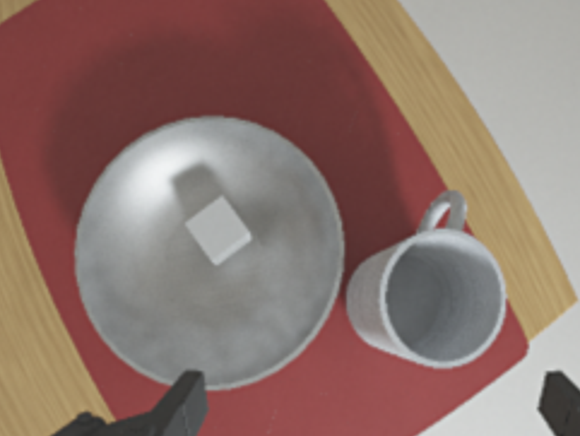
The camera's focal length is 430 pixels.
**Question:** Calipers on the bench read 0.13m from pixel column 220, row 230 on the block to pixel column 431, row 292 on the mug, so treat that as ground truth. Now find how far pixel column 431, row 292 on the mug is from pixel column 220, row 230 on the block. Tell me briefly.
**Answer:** According to the information above, 0.13m.

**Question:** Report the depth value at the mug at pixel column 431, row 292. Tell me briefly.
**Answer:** Depth: 0.248m.

